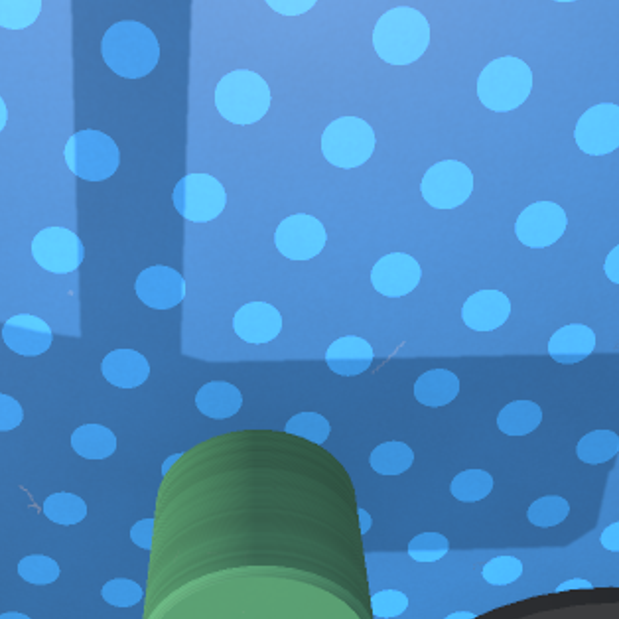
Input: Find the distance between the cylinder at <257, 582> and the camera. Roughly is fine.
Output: 13 centimetres
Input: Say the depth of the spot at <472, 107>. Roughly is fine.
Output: 13 centimetres
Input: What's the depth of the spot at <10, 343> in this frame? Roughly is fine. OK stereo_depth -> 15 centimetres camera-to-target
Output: 15 centimetres
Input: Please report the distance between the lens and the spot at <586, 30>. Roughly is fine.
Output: 13 centimetres
